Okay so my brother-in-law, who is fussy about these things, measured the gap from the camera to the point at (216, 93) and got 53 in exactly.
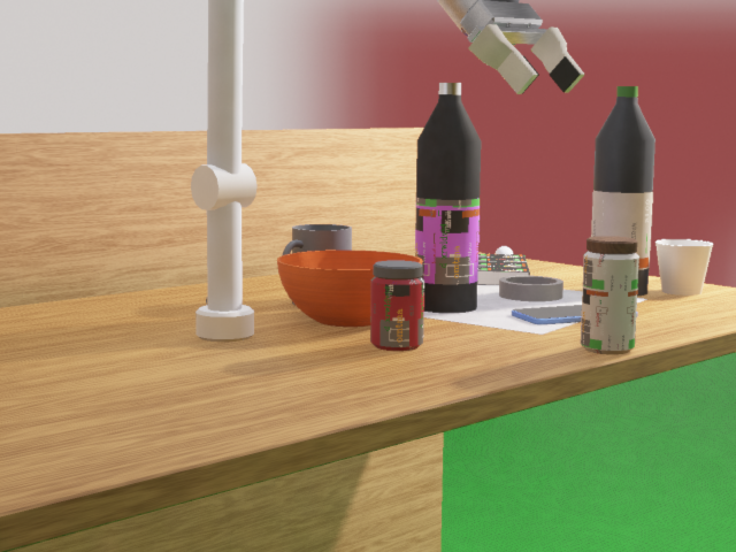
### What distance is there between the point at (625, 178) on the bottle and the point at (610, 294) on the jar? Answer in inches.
16.9 in

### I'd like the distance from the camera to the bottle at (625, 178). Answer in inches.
67 in

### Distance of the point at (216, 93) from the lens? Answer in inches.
53 in

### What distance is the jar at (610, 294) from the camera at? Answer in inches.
51.9 in

